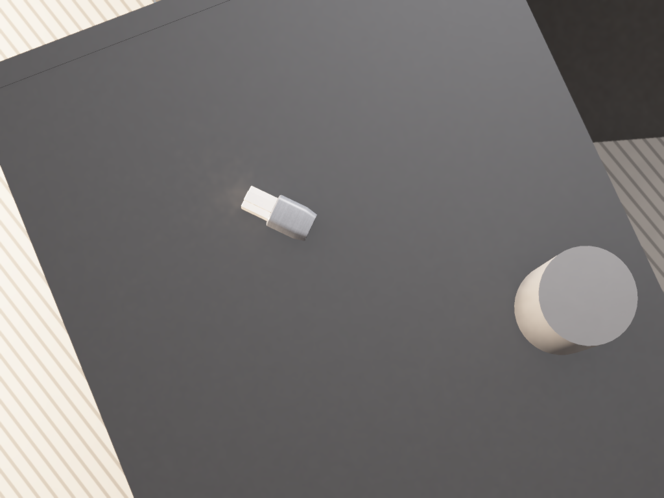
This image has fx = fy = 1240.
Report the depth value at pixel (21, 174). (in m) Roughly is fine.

0.62 m.

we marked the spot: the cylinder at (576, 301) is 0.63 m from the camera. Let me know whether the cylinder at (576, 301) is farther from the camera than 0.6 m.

Yes.

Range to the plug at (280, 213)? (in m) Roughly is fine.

The camera is 0.67 m from the plug at (280, 213).

